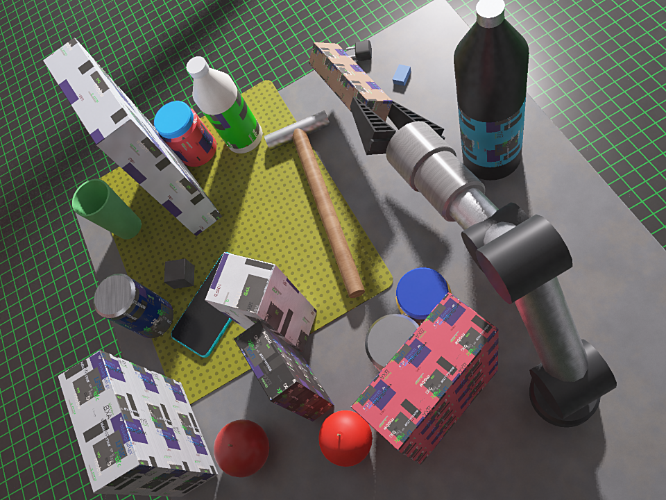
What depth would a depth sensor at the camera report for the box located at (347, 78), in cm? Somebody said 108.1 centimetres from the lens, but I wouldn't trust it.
~91.3 centimetres.
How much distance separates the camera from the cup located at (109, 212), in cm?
~95.6 centimetres.
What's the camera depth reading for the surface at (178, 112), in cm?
~98.4 centimetres.
